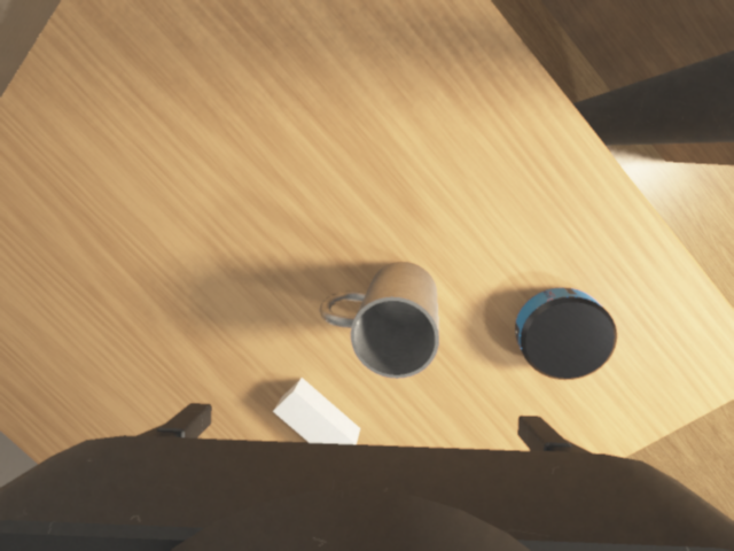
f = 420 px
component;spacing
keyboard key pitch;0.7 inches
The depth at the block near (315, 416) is 18 inches.
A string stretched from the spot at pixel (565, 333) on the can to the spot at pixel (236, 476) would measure 15 inches.
